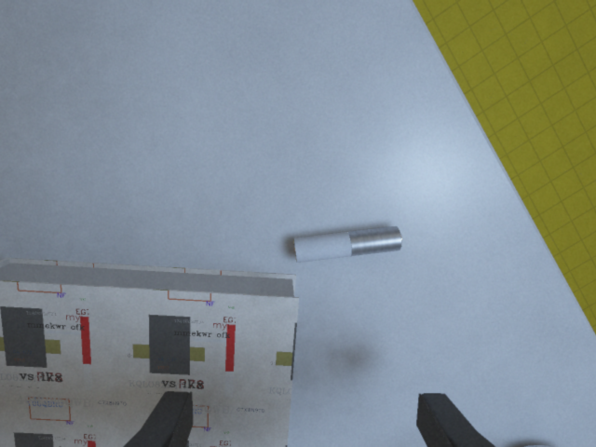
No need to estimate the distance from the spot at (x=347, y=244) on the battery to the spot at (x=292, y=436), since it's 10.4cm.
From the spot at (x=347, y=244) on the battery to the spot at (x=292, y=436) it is 10.4cm.
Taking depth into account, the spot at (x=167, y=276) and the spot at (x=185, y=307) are 2.4cm apart.
